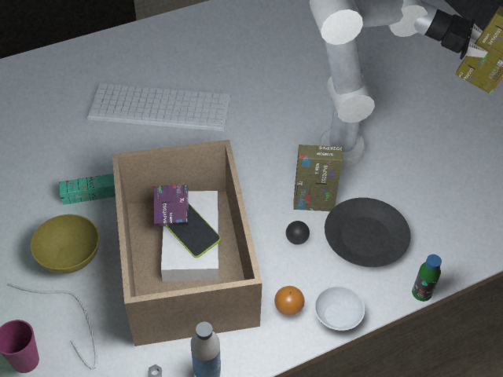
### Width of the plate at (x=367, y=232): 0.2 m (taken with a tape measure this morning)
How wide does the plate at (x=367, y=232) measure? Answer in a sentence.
The span of the plate at (x=367, y=232) from edge to edge is 0.2 m.

